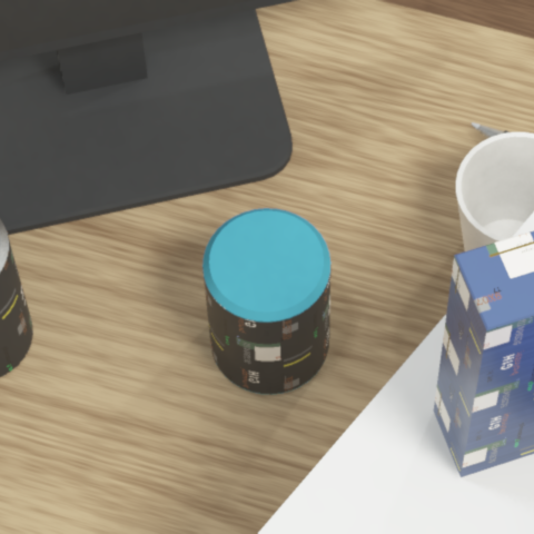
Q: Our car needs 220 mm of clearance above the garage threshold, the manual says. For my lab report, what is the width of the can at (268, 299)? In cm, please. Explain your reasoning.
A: Distance ≈ 115.6 cm
Edge pixels: (206, 301), (329, 301)
Span in the image = 329 − 206 = 123 px
Focal length ≈ 1990 px
Actual span = distance × span in the image ÷ focal length = 115.6 × 123 ÷ 1990 = 7.1 cm
